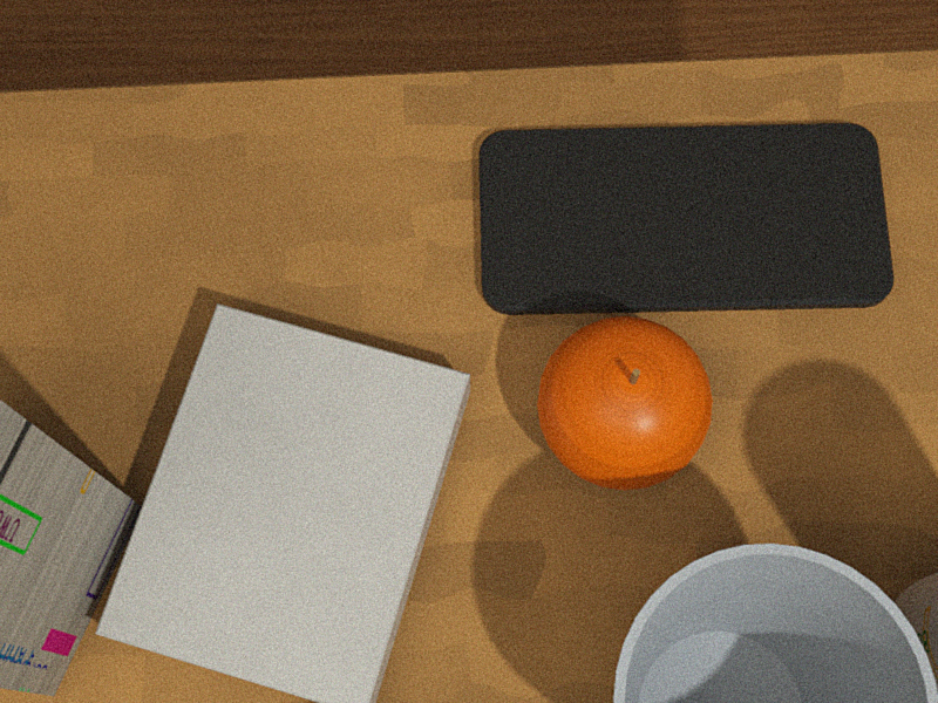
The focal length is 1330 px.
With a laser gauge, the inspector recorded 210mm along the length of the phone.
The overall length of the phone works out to 210mm.
